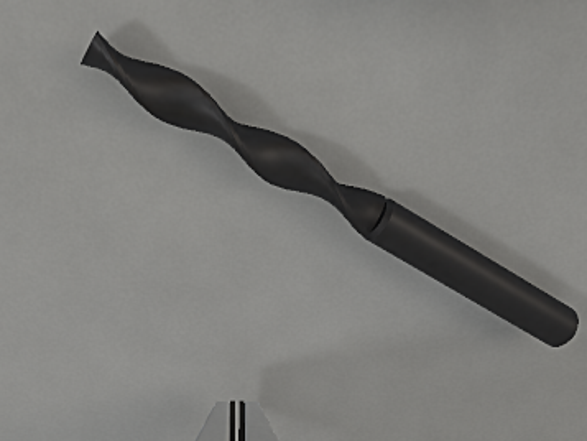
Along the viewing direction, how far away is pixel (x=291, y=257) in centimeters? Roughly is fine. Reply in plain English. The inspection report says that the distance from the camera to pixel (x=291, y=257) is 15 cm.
The camera is 15 cm from pixel (x=291, y=257).
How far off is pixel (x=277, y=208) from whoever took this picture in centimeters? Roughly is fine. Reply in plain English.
14 cm from the camera.
